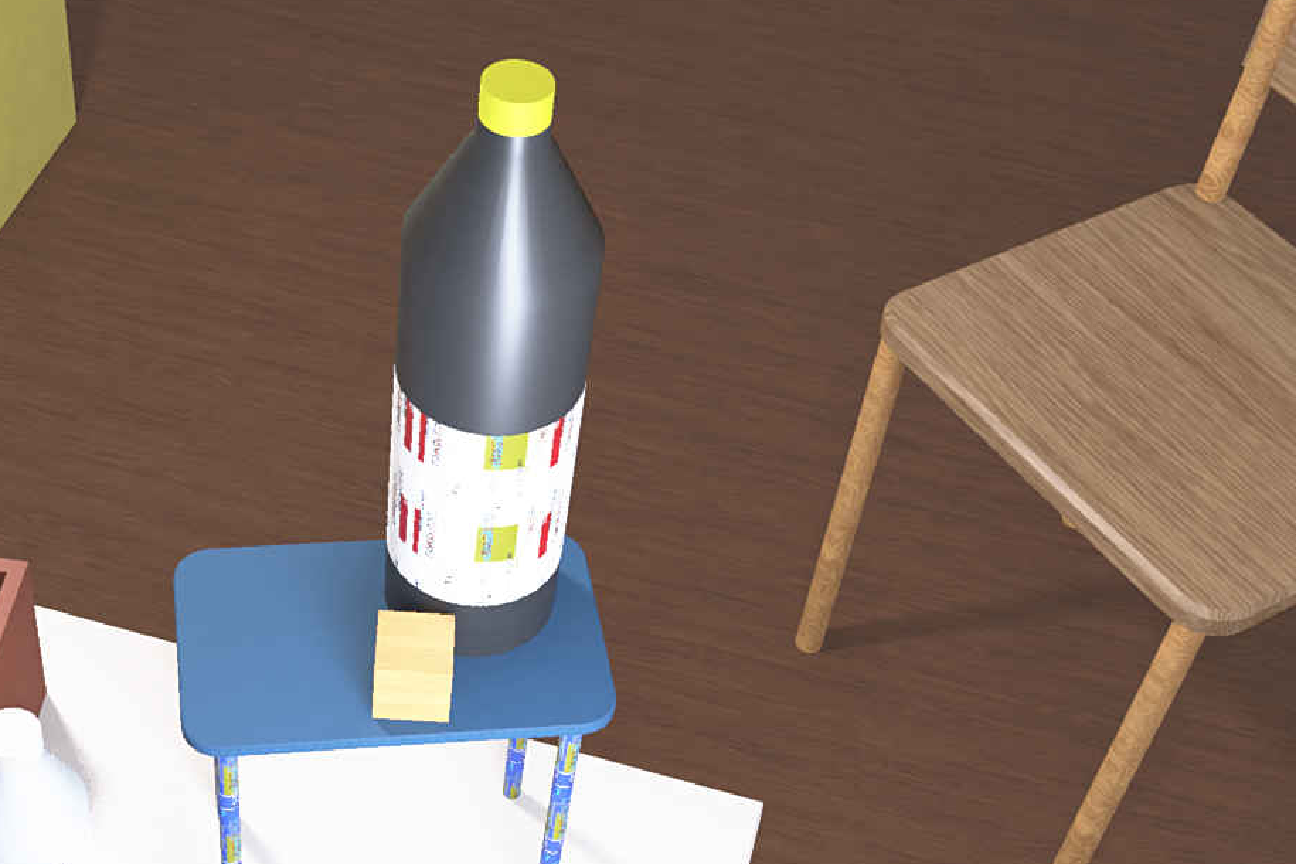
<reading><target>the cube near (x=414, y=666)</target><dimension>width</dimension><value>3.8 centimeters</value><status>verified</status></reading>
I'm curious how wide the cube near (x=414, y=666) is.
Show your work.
Actual span = 3.8 cm, as given
There's nothing to calculate: the width is 3.8 cm.
